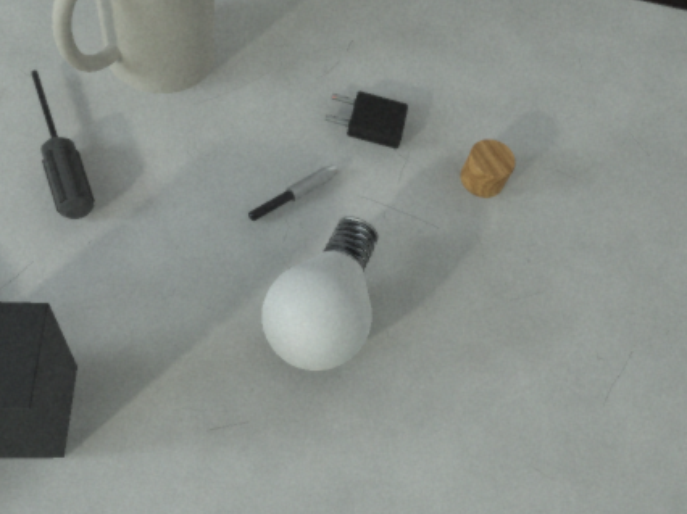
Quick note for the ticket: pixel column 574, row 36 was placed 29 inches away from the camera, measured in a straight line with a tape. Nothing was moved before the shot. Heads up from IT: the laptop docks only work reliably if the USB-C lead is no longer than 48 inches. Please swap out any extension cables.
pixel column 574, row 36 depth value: 29 inches
